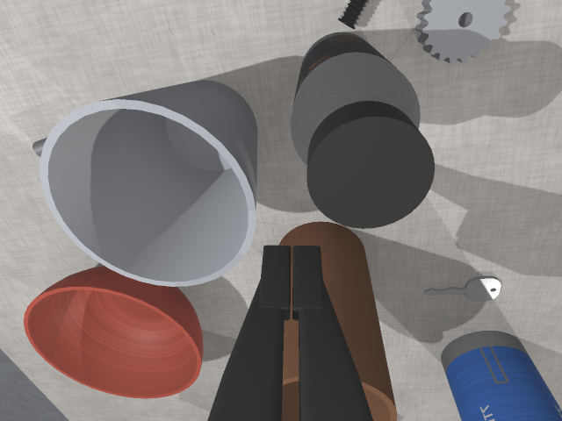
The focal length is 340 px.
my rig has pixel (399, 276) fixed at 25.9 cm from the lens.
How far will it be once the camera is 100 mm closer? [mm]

159 mm

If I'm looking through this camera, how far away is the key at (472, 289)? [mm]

around 256 mm

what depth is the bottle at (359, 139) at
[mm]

around 76 mm

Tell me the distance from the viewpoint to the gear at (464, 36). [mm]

around 159 mm

